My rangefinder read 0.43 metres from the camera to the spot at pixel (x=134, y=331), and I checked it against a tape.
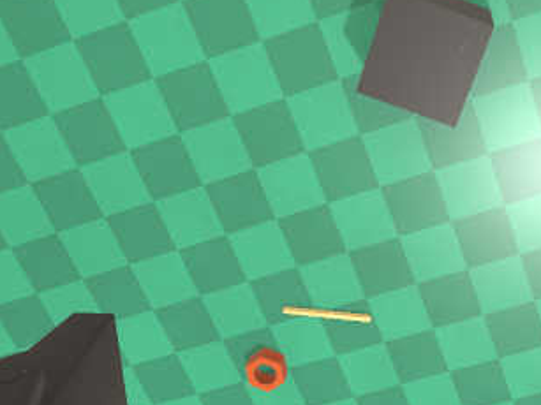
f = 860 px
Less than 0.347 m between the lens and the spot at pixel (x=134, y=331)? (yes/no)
No.
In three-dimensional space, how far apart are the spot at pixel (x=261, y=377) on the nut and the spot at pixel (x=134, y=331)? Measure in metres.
Around 0.065 m.
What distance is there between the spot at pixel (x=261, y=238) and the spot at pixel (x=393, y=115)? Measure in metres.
Around 0.084 m.
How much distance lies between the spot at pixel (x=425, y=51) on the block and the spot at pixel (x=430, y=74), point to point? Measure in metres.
Around 0.008 m.
